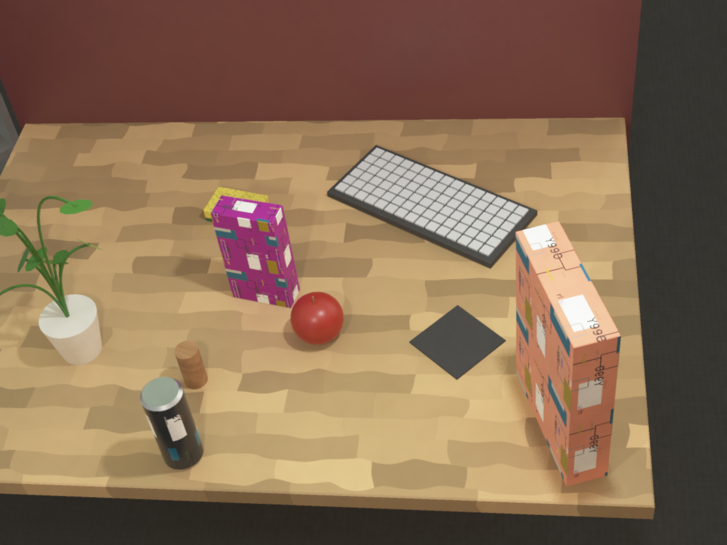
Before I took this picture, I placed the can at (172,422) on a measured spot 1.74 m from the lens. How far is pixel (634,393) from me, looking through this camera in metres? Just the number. 1.85
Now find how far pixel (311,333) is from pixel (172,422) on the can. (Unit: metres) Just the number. 0.31
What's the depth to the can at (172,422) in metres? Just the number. 1.74
